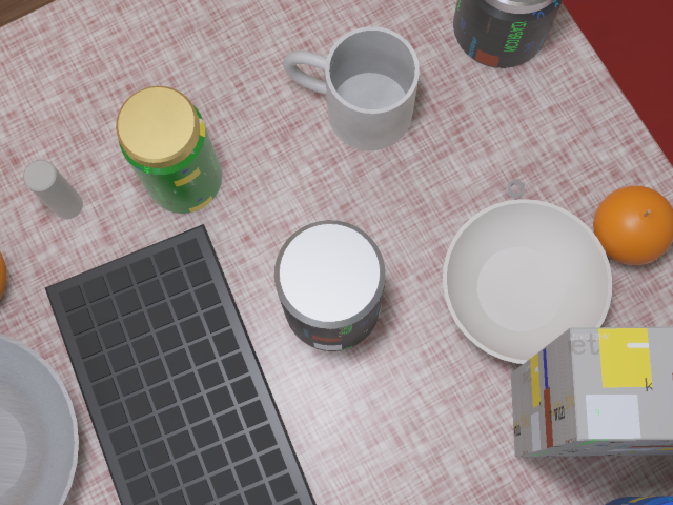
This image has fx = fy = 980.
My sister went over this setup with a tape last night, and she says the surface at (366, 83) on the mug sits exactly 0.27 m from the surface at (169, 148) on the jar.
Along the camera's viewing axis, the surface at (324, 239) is 0.87 m out.
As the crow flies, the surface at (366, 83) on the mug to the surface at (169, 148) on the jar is 0.27 m.
